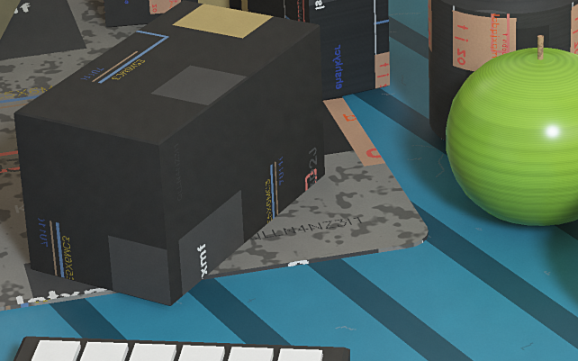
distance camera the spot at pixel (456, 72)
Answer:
97.9 cm
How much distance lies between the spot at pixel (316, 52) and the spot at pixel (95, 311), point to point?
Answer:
15.9 cm
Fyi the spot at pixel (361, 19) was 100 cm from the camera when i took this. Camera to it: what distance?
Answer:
100 cm
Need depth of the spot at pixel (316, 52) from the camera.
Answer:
91.1 cm
